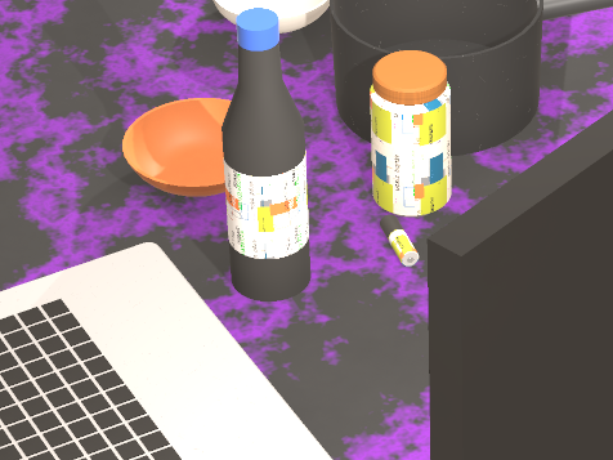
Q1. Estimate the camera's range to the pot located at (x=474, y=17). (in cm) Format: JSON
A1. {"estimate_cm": 252}

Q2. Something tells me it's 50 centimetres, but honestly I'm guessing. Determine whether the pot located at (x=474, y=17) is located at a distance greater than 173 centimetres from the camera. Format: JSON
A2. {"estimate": true}

